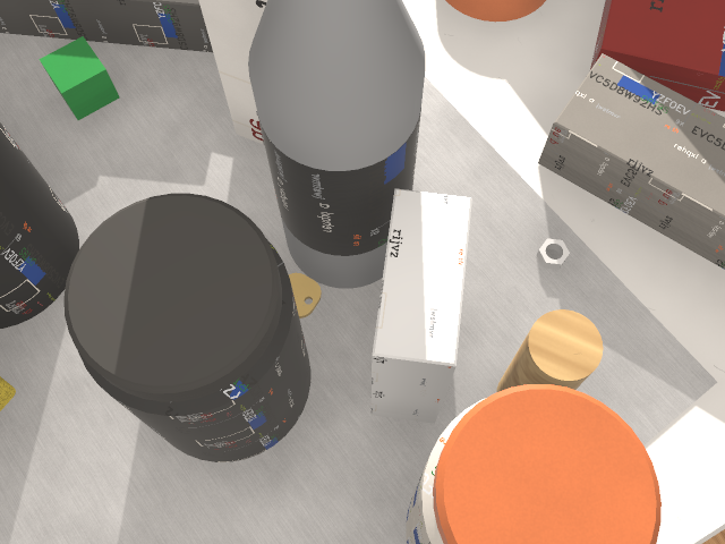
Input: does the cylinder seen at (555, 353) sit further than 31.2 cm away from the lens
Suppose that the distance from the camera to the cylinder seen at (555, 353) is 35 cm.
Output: yes
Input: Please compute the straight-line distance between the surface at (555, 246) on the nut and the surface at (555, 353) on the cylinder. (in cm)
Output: about 13 cm
